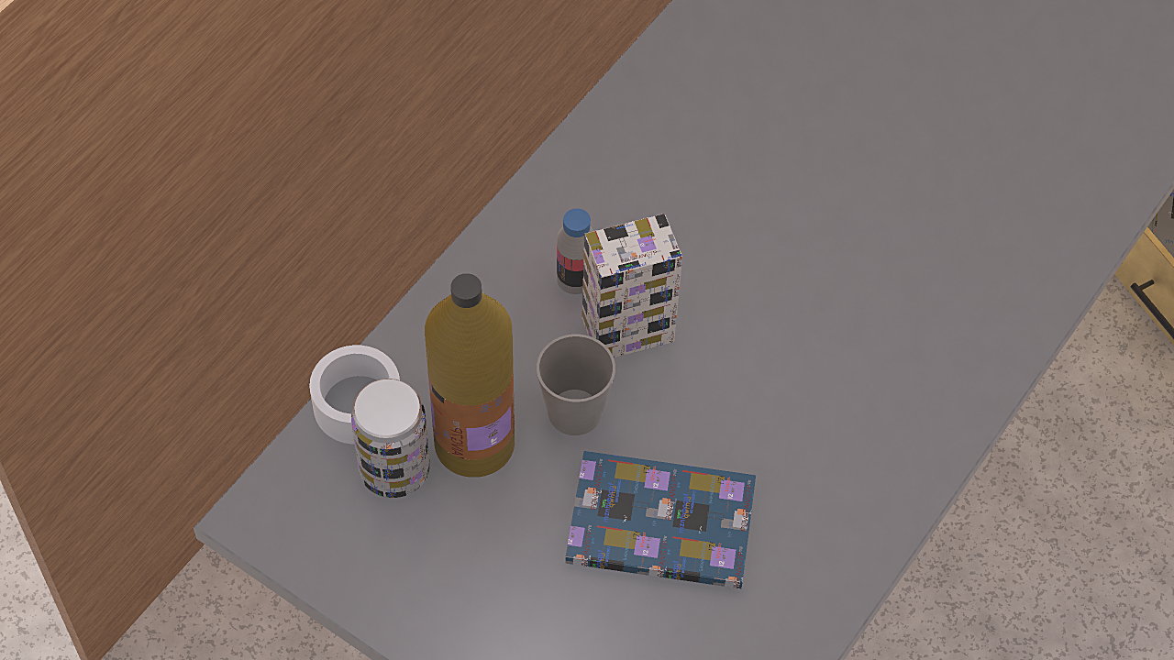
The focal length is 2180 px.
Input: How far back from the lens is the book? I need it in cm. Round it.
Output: 232 cm or so.
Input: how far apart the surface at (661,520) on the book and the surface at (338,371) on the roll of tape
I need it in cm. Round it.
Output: 40 cm
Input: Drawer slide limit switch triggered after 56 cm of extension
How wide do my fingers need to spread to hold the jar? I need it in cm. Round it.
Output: Close to 8 cm.
